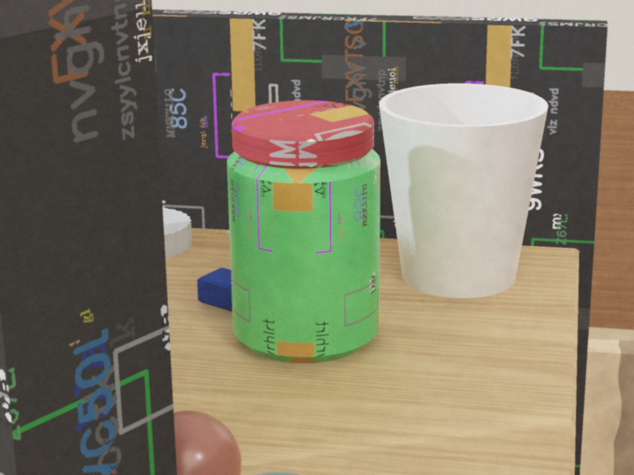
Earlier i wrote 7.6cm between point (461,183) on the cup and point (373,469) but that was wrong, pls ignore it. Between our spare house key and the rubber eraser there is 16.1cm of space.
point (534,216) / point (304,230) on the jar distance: 28.3cm
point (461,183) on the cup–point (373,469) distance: 18.3cm
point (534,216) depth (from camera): 85.1cm
